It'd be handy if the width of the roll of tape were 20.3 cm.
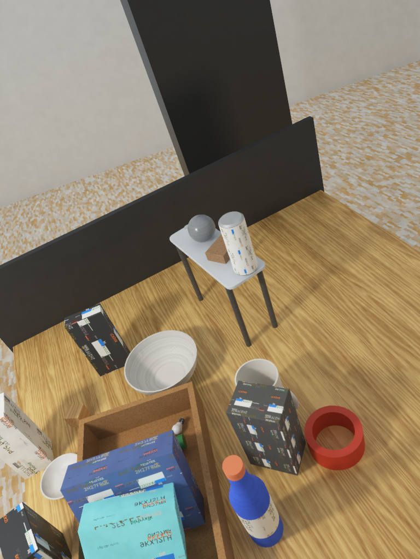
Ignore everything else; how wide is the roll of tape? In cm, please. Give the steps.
Depth ≈ 82.2 cm
Edges: (307, 444), (362, 431)
Size in the image = √((362 − 307)² + (444 − 431)²) = 57 px
Focal length ≈ 460 px
Physical size = depth × size in the image / focal length = 82.2 × 57 / 460 = 10.2 cm
